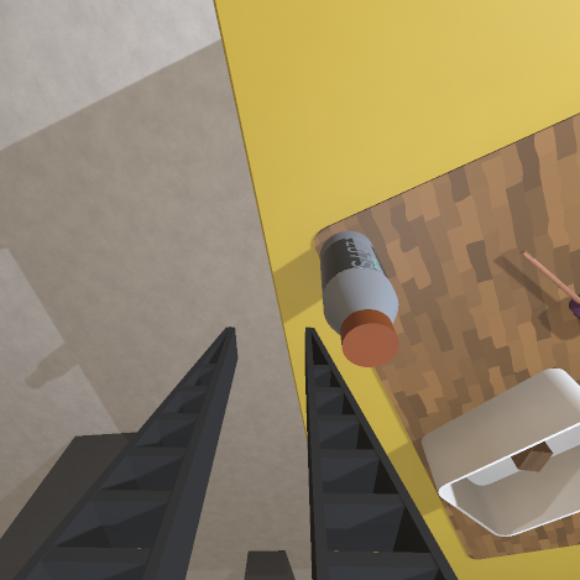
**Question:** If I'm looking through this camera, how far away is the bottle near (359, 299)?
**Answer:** Roughly 179 mm.

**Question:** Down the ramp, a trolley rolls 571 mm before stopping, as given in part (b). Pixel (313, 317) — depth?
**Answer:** Roughly 307 mm.

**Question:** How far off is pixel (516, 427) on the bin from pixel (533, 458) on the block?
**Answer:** Roughly 71 mm.

